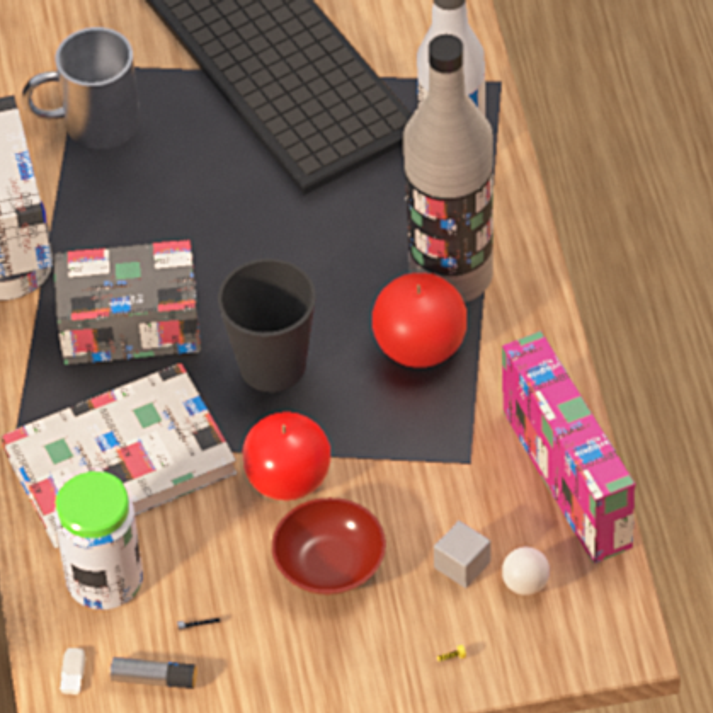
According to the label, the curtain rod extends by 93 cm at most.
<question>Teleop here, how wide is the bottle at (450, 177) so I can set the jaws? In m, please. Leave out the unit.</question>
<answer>0.07</answer>
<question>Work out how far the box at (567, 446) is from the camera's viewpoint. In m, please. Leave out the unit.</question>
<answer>3.06</answer>
